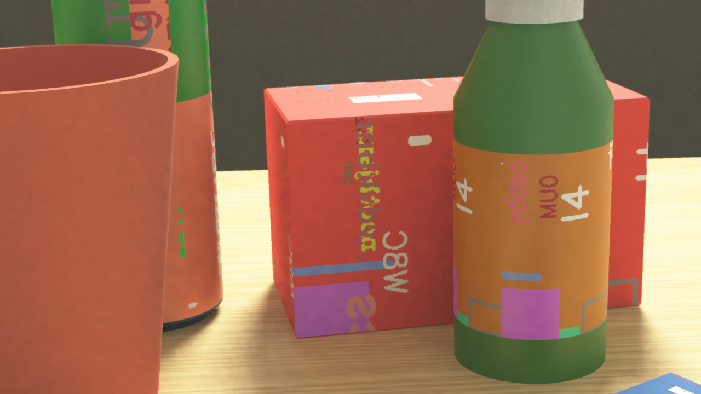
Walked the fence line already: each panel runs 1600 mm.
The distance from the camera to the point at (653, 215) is 547 mm.
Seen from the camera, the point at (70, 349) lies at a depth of 335 mm.
